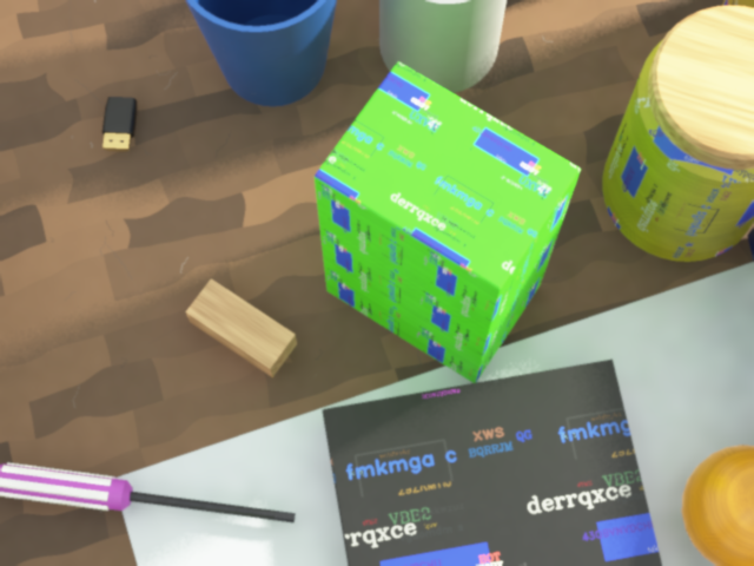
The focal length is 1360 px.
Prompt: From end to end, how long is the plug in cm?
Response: 3.1 centimeters.

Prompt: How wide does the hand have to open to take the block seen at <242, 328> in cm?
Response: 2.4 centimeters.

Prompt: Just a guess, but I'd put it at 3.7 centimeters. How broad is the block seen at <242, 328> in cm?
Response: 2.4 centimeters.

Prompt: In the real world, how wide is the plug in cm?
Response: 1.7 centimeters.

